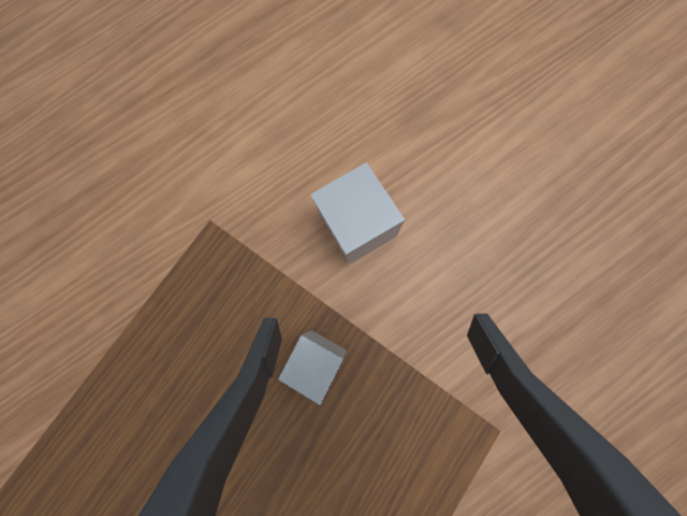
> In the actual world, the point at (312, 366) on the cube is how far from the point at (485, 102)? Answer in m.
0.294 m
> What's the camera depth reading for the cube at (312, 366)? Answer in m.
0.184 m
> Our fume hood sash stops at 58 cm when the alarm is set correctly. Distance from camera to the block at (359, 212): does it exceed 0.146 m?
yes
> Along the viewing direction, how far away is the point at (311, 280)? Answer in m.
0.232 m
